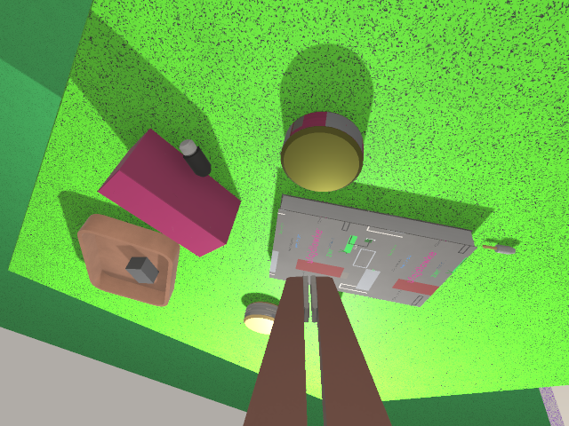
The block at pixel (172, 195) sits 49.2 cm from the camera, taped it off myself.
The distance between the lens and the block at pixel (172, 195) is 49.2 cm.
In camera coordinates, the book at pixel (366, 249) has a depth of 59.1 cm.
